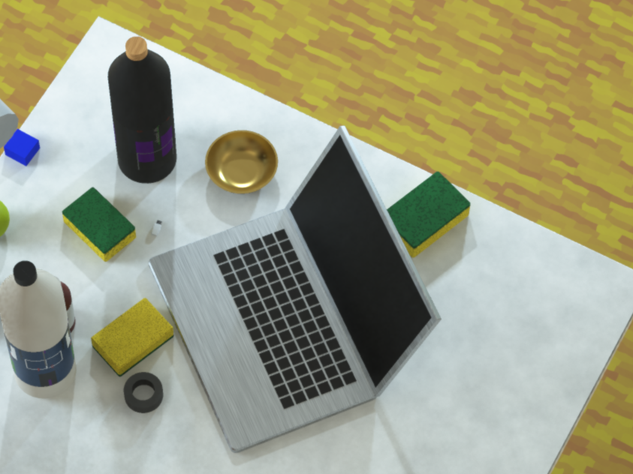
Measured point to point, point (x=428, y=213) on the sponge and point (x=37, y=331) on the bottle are 63 cm apart.
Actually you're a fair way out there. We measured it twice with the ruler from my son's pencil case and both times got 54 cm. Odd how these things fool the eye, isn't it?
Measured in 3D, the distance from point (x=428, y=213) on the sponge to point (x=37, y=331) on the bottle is 54 cm.
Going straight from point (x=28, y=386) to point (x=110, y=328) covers 12 cm.
